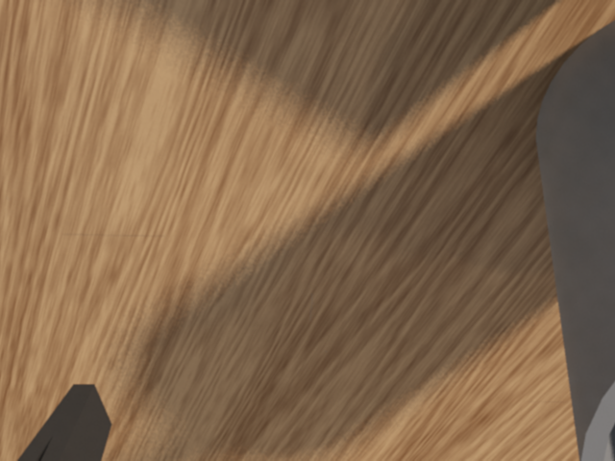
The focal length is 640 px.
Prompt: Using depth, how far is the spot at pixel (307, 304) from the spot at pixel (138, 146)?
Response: roughly 67mm

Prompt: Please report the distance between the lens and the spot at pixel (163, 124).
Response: Approximately 161mm.

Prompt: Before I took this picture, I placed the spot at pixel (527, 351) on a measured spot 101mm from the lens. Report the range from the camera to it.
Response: It's 101mm away.

